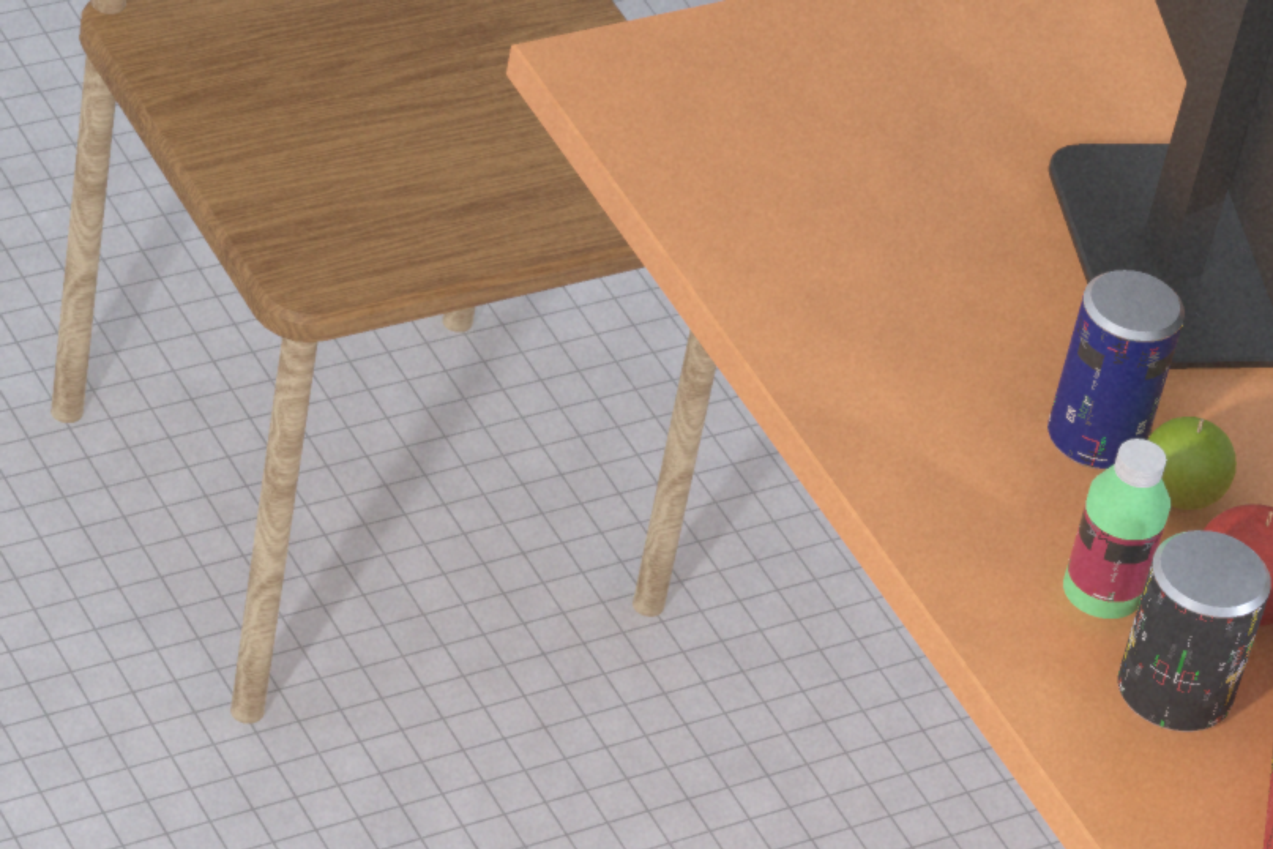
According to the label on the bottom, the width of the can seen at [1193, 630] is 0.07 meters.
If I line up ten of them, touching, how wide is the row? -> 0.7 meters
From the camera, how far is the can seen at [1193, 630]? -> approx. 3.11 meters
